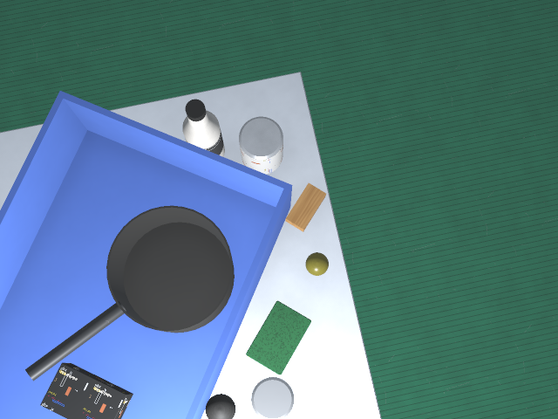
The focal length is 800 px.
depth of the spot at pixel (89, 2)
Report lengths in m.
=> 2.34
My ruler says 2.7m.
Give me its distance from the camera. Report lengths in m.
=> 2.7
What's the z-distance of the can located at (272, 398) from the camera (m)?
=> 1.4
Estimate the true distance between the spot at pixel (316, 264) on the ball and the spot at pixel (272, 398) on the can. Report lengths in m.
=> 0.28
